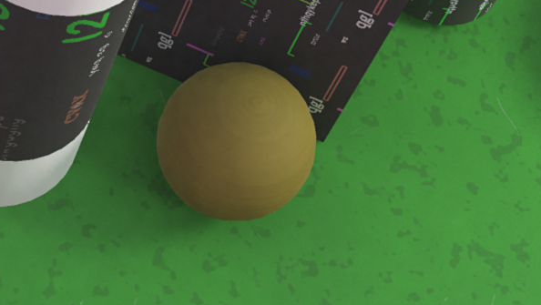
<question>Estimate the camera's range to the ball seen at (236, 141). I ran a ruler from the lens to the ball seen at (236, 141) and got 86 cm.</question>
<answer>86 cm</answer>
